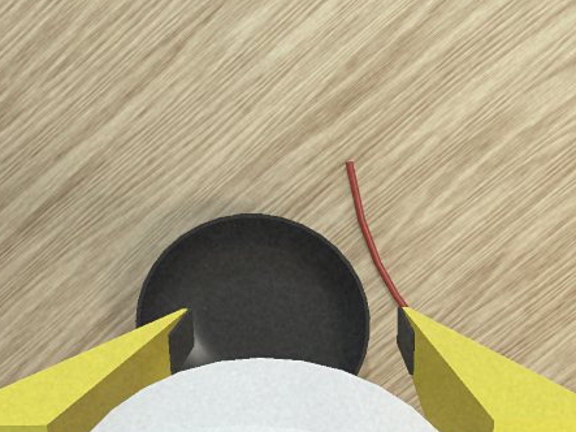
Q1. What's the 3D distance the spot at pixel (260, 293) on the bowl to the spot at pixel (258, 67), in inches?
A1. 7

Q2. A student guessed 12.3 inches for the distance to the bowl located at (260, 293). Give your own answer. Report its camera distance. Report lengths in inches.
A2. 13.3

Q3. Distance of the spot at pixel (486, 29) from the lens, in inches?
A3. 11.9

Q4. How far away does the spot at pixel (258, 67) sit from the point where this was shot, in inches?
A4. 12.4

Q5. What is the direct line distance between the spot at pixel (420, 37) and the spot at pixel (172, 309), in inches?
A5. 11.2

